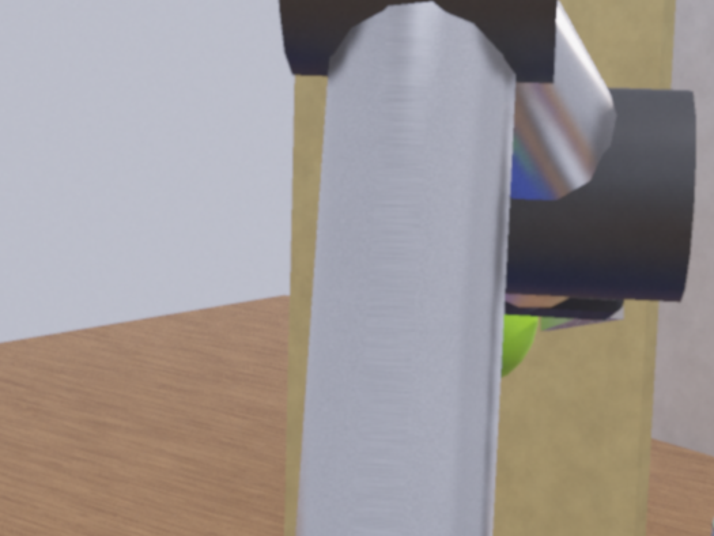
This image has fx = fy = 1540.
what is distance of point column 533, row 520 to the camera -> 294.5 centimeters.
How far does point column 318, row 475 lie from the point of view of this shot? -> 45.6 centimeters.
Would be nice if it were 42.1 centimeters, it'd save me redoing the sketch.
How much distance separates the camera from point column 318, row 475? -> 45.6 centimeters.
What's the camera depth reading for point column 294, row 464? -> 331.9 centimeters.
